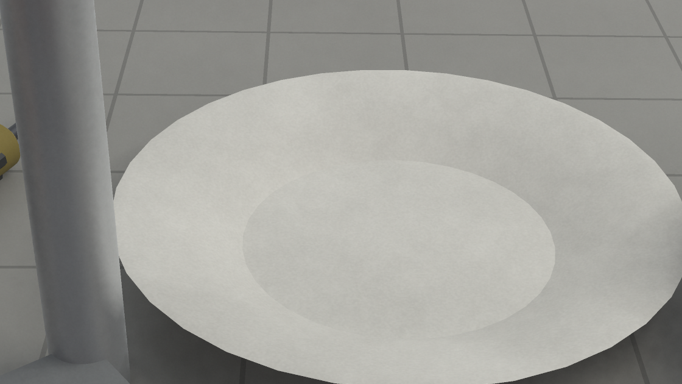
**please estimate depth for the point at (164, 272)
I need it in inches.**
11.7 inches

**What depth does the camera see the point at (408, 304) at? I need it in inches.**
12 inches

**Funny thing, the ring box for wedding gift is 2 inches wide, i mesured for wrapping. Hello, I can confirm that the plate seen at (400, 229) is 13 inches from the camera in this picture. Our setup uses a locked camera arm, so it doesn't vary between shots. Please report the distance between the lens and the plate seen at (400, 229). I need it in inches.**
13 inches

